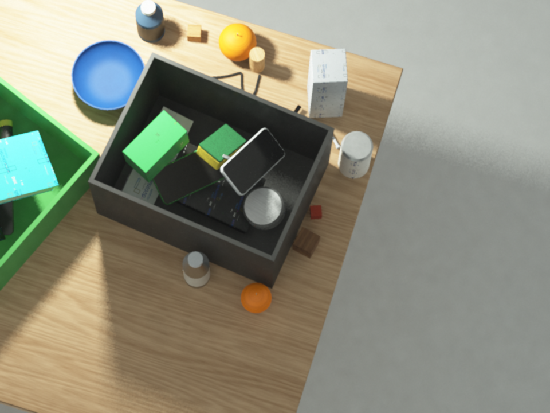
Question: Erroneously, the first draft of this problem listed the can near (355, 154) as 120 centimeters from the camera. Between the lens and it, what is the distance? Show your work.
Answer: Actual size: about 6.4 cm
Edge pixels: (339, 152), (370, 157)
Apparent size = sqrt((370 - 339)^2 + (157 - 152)^2) = 31 px
Focal length: about 1700 px
Distance = focal length * actual size / apparent size = 1700 * 6.4 / 31 = 351.0 cm
